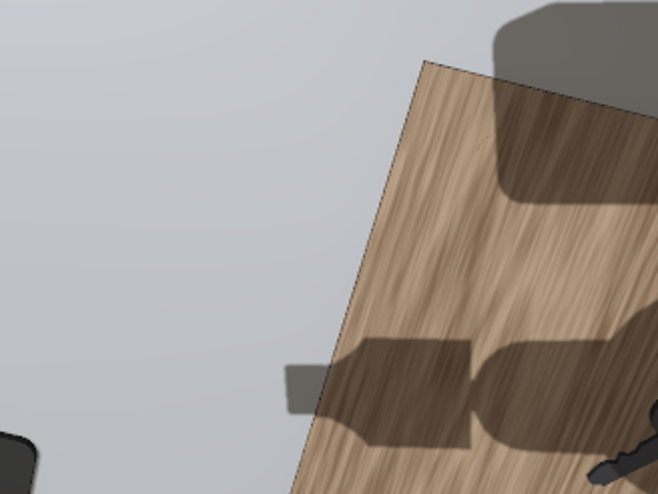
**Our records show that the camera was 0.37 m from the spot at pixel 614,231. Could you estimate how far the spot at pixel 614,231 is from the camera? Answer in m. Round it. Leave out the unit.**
0.37

